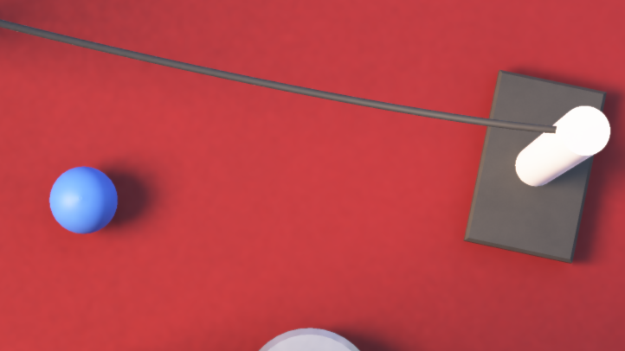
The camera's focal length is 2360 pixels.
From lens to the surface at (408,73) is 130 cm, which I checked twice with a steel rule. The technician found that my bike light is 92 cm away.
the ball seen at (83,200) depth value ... 126 cm
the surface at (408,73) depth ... 130 cm
